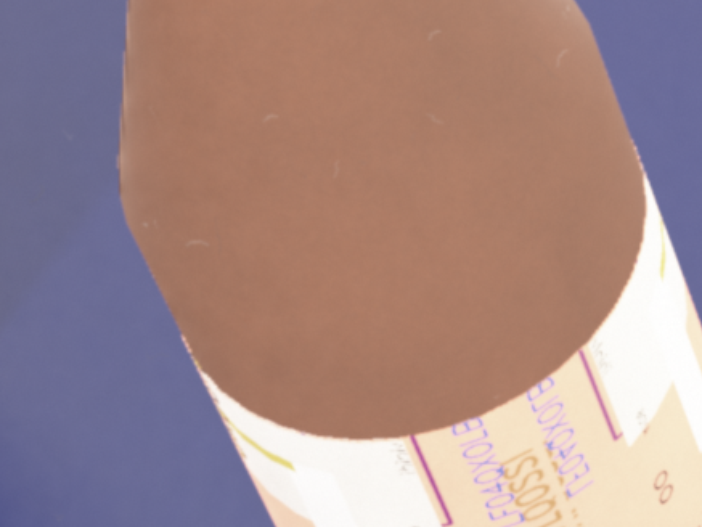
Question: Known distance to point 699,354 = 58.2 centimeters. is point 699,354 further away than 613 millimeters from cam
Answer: no

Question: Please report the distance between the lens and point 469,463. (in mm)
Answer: 557 millimeters

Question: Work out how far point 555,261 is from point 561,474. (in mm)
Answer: 31 millimeters

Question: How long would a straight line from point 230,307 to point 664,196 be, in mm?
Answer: 165 millimeters

